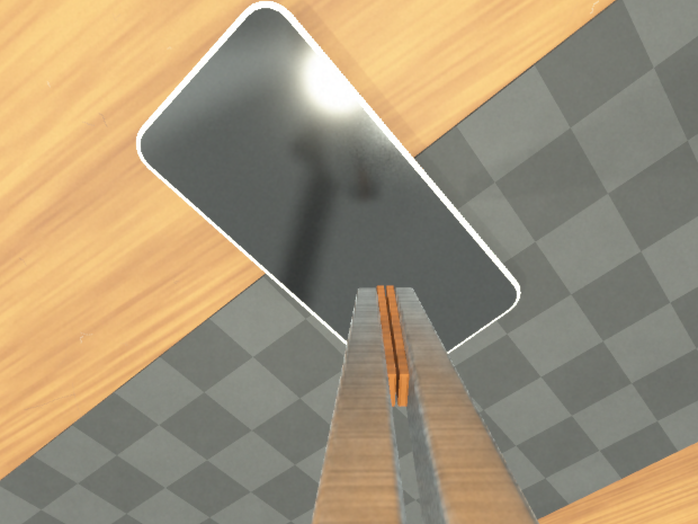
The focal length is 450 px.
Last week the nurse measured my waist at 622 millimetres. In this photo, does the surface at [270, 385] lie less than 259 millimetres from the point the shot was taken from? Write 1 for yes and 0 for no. 1
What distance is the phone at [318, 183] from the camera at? 170 millimetres
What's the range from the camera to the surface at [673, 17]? 156 millimetres
